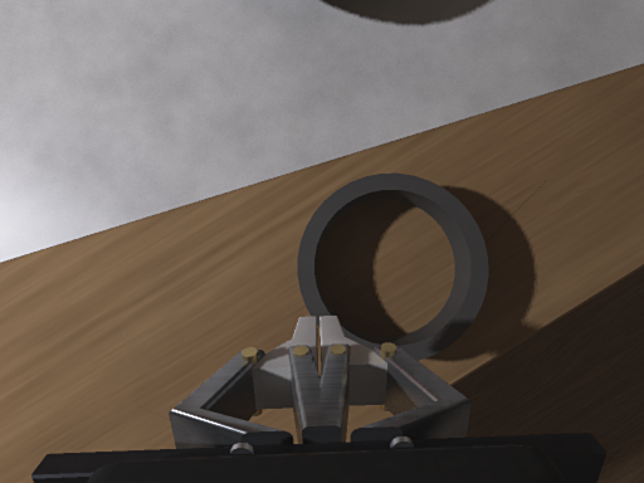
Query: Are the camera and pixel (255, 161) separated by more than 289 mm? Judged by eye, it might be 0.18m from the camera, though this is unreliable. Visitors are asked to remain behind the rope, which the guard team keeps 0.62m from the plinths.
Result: Nope.
